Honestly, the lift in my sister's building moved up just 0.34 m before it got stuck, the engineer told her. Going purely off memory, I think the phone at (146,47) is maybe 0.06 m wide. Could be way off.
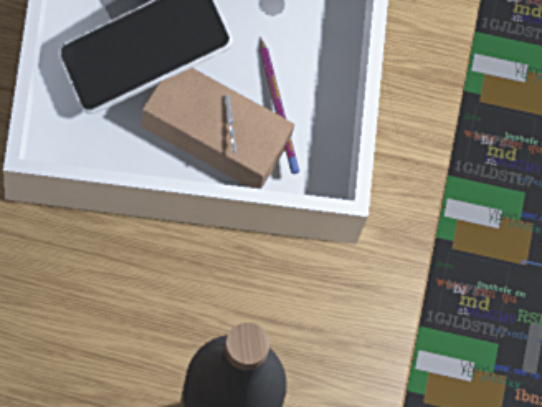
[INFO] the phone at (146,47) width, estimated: 0.07 m
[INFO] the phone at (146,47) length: 0.14 m
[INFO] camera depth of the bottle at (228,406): 1.7 m
